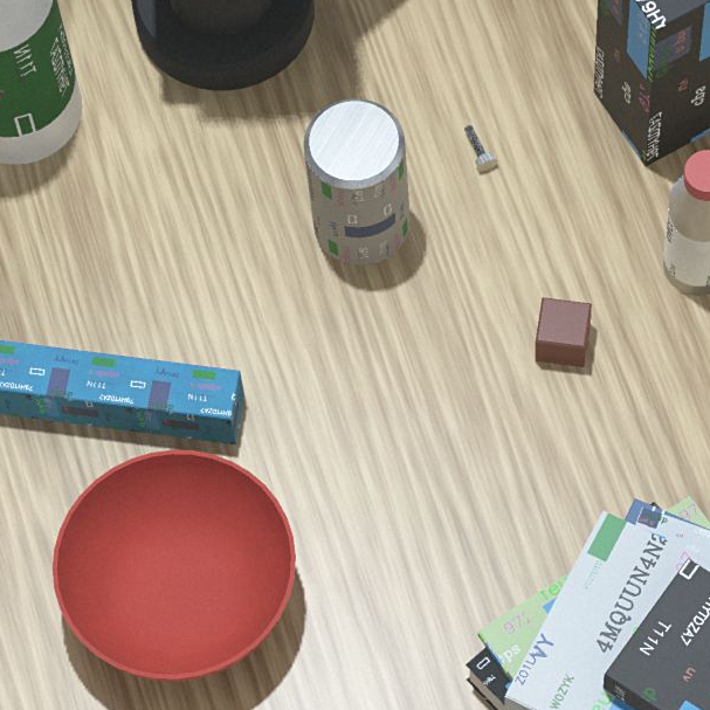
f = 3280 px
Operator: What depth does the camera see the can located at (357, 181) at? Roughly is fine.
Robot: 2.1 m.
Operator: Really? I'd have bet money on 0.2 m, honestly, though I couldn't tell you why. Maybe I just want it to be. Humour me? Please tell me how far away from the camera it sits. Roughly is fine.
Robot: 2.1 m.
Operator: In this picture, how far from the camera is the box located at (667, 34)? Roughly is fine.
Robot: 2.1 m.
